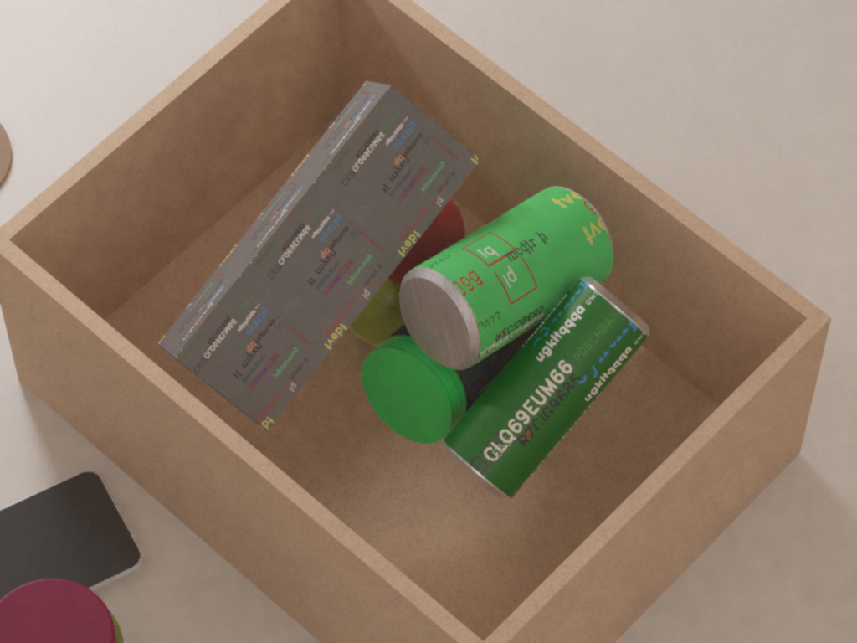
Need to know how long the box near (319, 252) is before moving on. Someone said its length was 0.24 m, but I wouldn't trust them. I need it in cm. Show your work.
Depth ~ 175.1 cm
Opposite edges: (212, 387), (427, 114)
Span in pixels = sqrt((427 - 212)**2 + (387 - 114)**2) = 347 px
Focal length ~ 3000 px
True span = depth * span in pixels / focal length = 175.1 * 347 / 3000 = 20.3 cm
